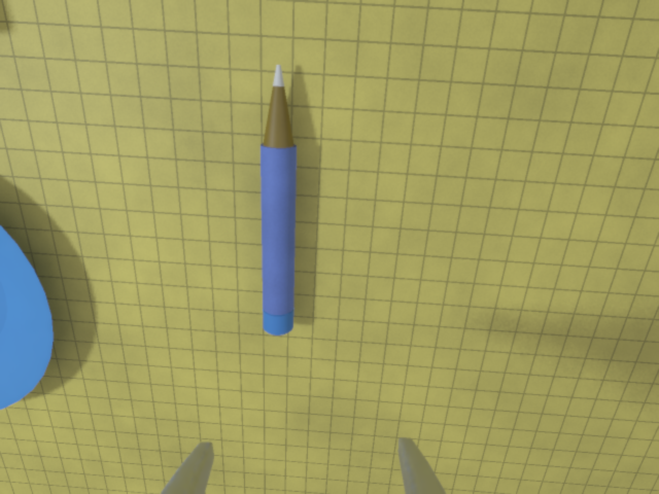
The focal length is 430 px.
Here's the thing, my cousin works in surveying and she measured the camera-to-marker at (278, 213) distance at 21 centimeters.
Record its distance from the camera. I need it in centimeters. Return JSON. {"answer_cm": 21}
